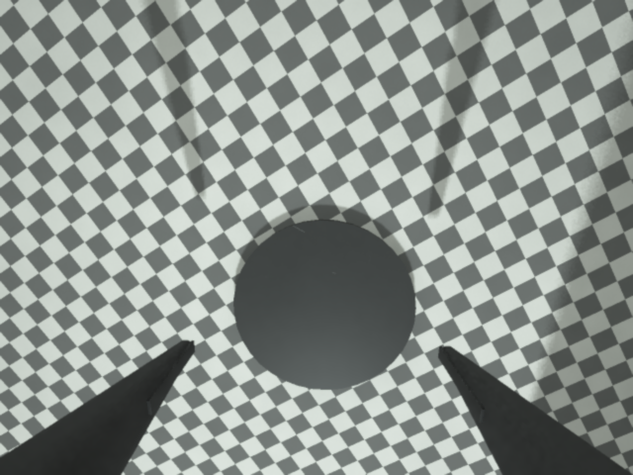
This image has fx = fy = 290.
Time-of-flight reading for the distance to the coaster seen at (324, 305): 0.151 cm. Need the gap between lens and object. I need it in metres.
About 0.151 m, going by the photo. Is 0.151 cm a typo?
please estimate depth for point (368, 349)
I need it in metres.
0.156 m
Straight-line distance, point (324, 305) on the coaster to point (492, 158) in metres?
0.106 m
